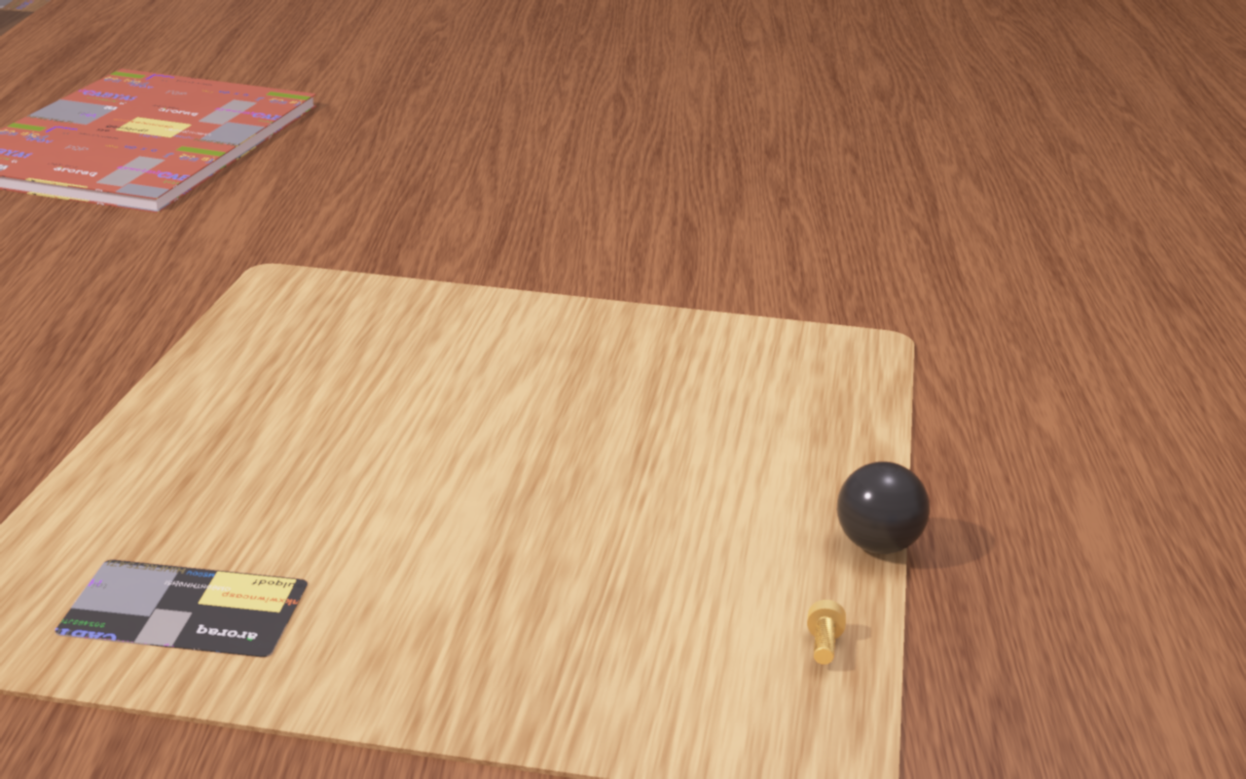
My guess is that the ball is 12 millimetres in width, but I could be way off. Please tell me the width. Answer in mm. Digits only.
39
